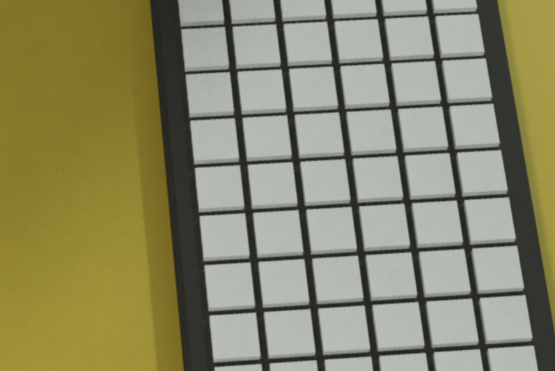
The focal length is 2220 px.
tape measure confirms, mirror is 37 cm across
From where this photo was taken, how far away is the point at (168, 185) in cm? ~79.4 cm
